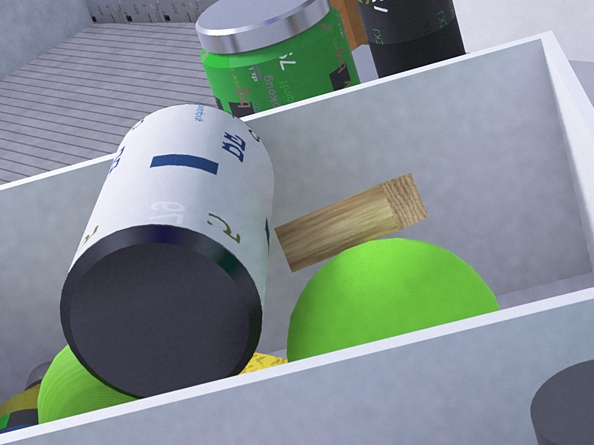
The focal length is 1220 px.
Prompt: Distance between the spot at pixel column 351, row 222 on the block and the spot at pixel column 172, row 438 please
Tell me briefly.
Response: Looks like 117 millimeters.

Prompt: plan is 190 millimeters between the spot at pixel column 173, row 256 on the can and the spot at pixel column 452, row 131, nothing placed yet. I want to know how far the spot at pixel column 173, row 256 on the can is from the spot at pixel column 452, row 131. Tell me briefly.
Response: I get 184 millimeters.

